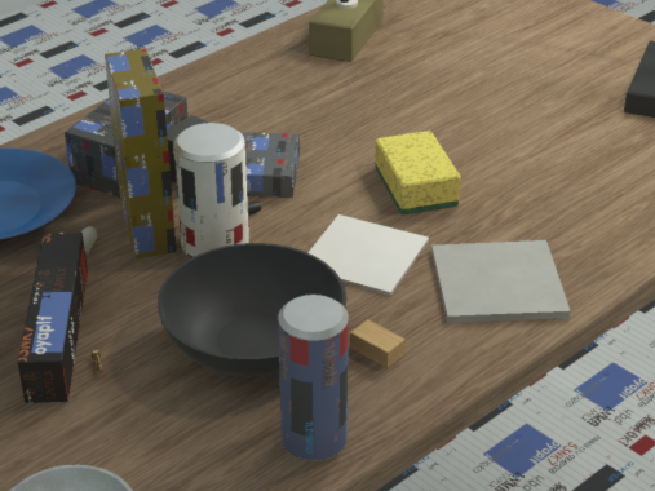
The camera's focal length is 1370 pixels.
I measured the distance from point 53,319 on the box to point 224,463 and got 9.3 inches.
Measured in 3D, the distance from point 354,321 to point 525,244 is 8.9 inches.
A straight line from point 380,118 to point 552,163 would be 9.1 inches long.
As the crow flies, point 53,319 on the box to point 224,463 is 9.3 inches.
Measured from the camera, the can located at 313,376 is 47.6 inches away.
